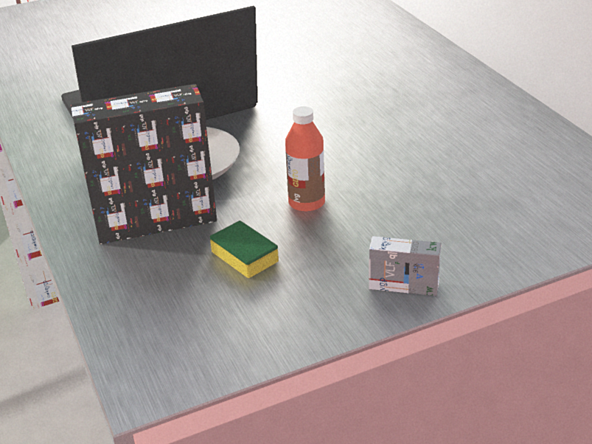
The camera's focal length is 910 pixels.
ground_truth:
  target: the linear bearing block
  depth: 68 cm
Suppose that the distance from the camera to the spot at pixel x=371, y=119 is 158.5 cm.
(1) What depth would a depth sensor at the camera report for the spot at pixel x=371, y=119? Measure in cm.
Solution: 158.5 cm
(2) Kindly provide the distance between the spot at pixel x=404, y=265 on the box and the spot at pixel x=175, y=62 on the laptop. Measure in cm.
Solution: about 57.2 cm
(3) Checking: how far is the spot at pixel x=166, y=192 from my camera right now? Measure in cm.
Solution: about 130.2 cm
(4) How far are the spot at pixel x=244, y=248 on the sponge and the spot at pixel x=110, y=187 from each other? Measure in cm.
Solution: about 20.9 cm
